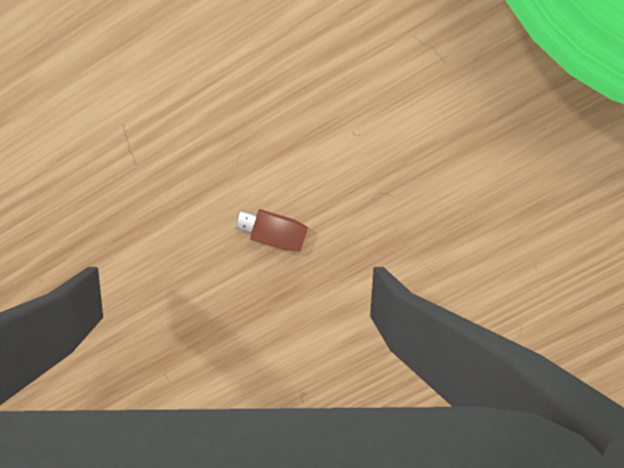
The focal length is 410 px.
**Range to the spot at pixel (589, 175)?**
18.1 centimetres

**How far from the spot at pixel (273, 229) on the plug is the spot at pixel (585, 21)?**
13.3 centimetres

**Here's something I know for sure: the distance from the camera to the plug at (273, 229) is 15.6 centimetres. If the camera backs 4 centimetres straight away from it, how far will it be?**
19.6 centimetres

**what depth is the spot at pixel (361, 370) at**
18 centimetres

